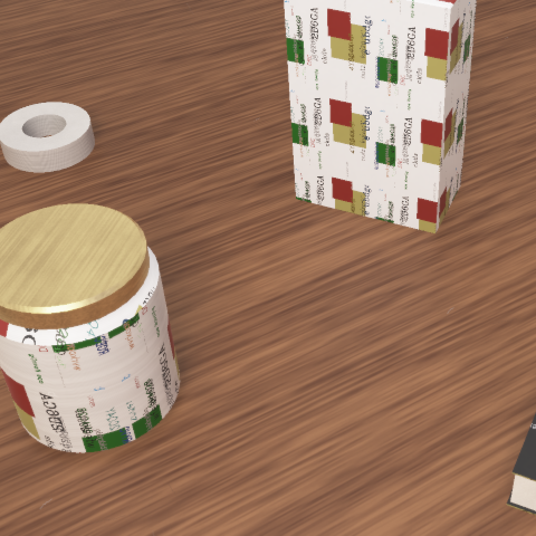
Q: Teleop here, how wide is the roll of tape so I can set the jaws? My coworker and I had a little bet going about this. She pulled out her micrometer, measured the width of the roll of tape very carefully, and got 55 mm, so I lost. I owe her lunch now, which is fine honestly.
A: 55 mm
